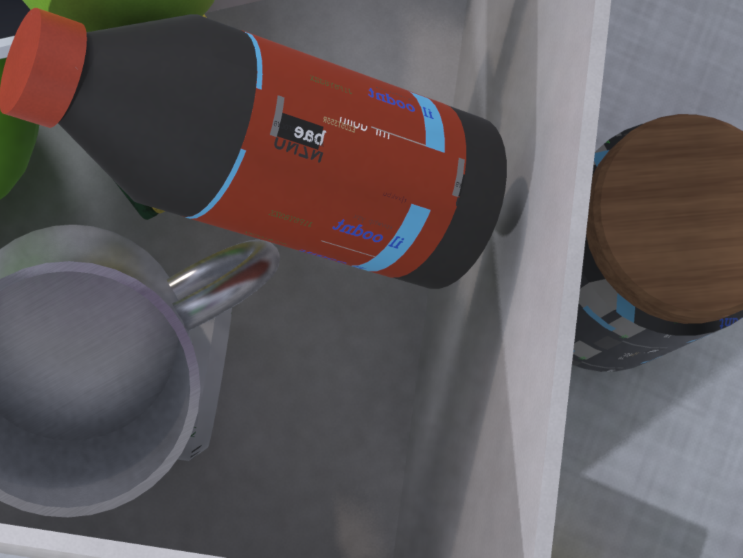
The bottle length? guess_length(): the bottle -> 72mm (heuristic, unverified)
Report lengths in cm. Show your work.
Depth: about 43.3 cm
Edges: (8, 52), (495, 224)
Size in the image = sqrt((495 - 8)^2 + (224 - 52)^2) = 516 px
Focal length: about 1510 px
Physical size = depth * size in the image / focal length = 43.3 * 516 / 1510 = 14.8 cm
